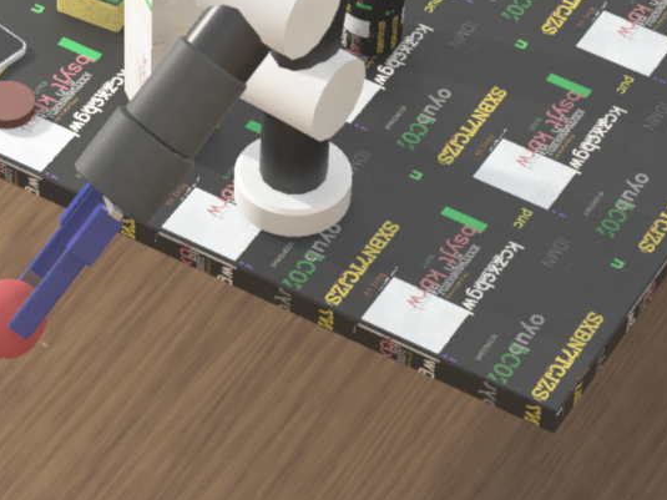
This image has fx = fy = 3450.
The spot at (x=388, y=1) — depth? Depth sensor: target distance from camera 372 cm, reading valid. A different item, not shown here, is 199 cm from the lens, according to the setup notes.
372 cm

